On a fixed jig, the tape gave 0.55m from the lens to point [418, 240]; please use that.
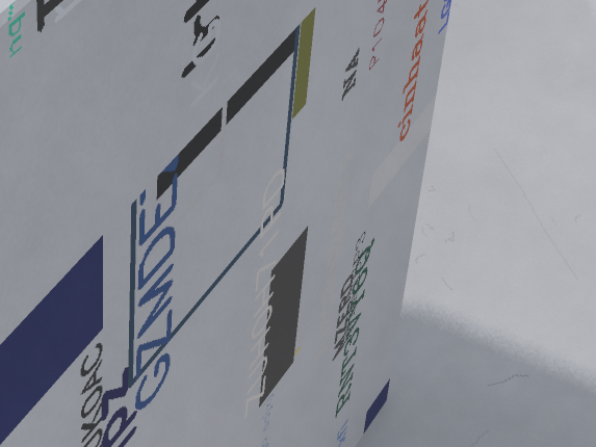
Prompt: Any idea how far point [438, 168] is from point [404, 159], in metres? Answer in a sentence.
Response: I get 0.154 metres.

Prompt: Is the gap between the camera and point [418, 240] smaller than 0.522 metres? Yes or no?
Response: no

